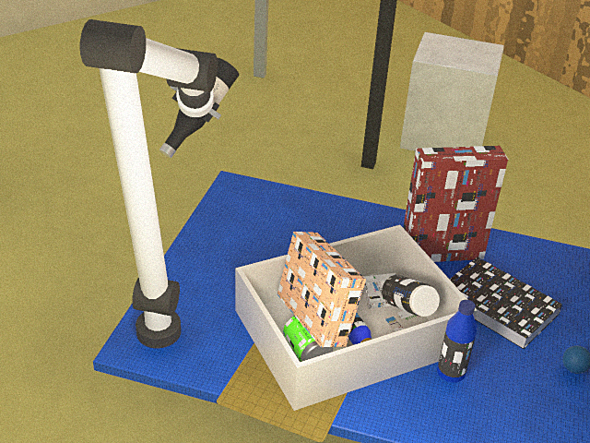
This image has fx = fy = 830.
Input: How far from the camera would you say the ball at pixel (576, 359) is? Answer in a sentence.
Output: Its depth is about 167 centimetres.
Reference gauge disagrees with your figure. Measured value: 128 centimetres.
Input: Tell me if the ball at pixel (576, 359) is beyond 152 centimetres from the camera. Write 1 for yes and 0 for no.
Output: 0
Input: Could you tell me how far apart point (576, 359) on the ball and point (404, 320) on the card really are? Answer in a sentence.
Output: I get 28 centimetres.
